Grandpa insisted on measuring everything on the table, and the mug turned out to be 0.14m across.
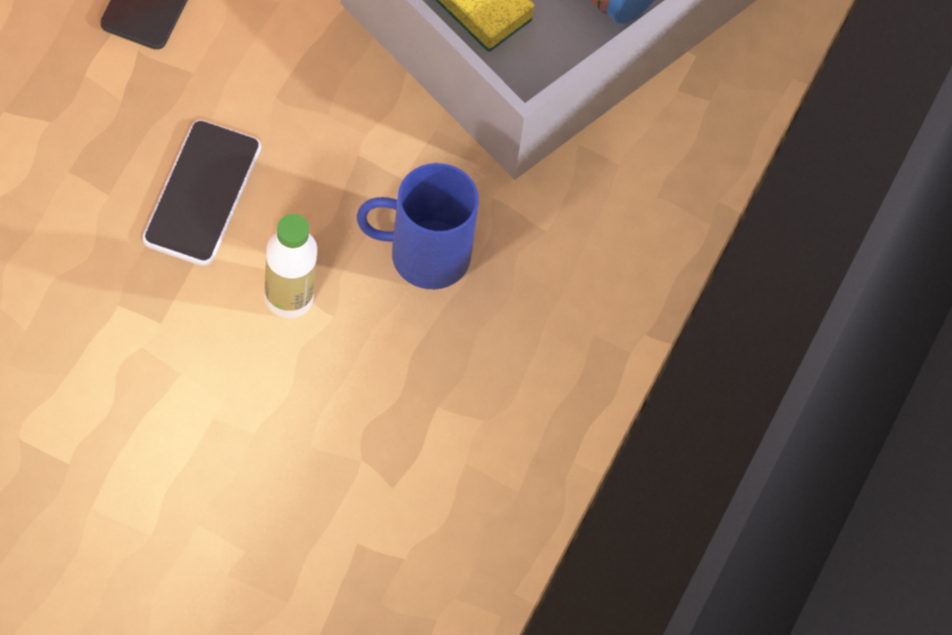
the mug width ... 0.14m.
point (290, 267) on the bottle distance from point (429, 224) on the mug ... 0.25m.
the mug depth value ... 5.8m.
